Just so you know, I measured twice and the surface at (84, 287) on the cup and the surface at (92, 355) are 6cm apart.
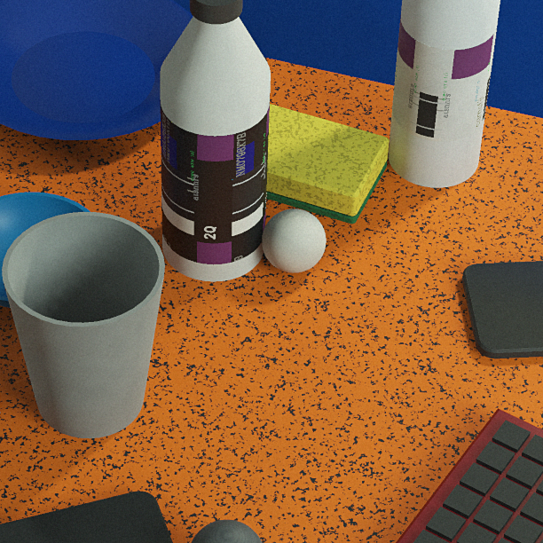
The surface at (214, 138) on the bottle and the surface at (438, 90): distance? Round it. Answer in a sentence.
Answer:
It comes to 13cm.
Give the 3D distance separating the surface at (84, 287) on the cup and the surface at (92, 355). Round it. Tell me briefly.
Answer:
Straight line: 6cm.
